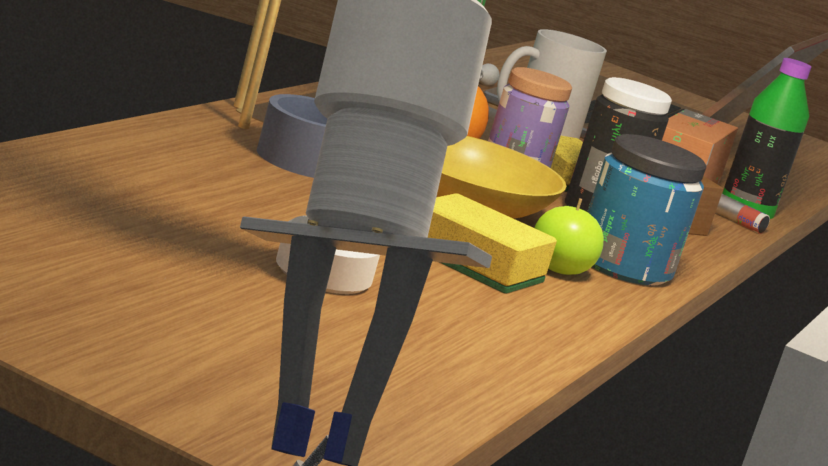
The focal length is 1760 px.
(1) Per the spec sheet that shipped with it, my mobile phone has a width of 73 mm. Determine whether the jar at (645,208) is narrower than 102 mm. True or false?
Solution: True
